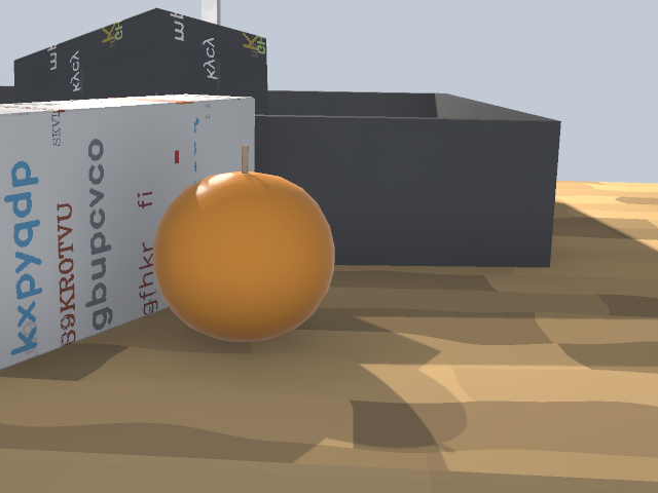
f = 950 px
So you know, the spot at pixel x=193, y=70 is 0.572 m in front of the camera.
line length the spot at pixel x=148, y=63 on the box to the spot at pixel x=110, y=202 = 0.222 m
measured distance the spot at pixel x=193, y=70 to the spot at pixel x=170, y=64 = 0.019 m
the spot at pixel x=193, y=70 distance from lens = 0.572 m
